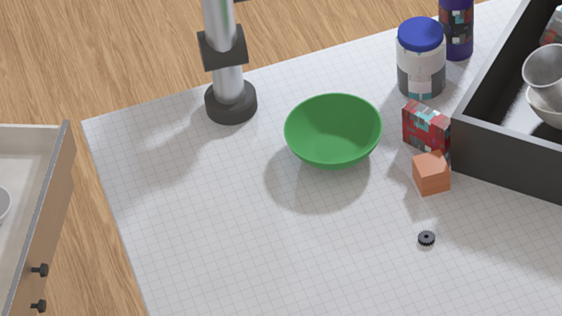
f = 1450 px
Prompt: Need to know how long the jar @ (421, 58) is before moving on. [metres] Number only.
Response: 0.14

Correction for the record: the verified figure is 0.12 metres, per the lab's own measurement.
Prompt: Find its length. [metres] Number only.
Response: 0.12

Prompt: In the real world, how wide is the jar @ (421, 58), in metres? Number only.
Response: 0.07

